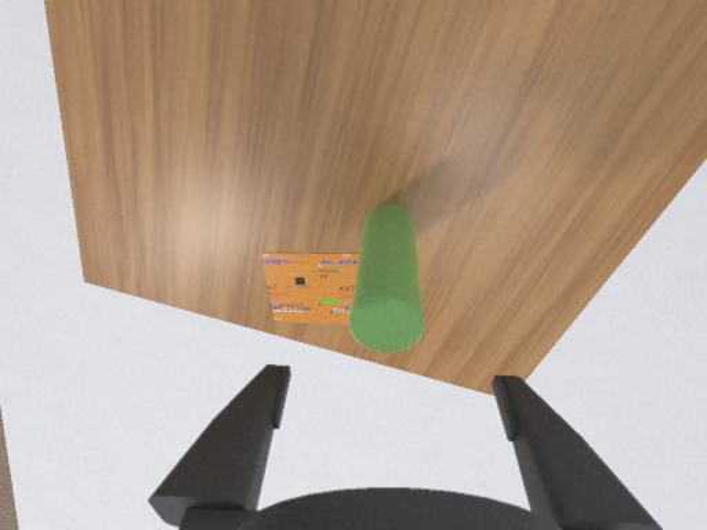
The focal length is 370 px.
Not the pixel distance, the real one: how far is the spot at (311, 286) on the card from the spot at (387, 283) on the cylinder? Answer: about 10.6 centimetres
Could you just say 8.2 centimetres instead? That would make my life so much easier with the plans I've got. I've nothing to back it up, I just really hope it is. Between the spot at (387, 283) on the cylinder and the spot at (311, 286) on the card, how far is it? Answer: about 10.6 centimetres
